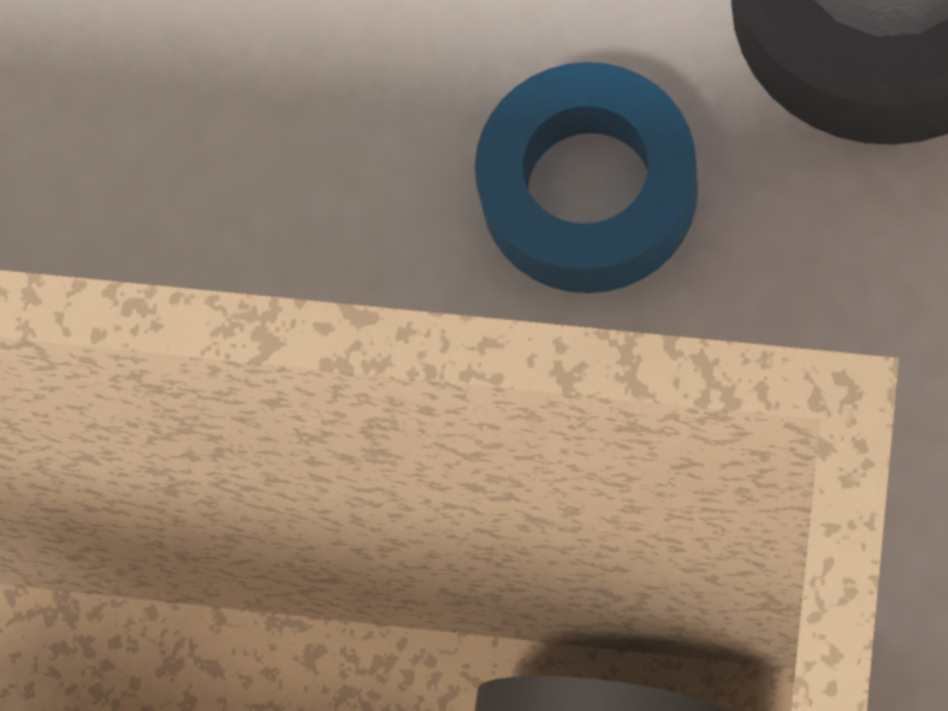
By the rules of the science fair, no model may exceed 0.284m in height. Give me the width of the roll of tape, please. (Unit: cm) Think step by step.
Distance ≈ 77.3 cm
Endpoints: (477, 187), (695, 167)
Apparent size = √((695 − 477)² + (187 − 167)²) = 219 px
Focal length ≈ 3040 px
Actual size = distance × apparent size ÷ focal length = 77.3 × 219 ÷ 3040 = 5.6 cm
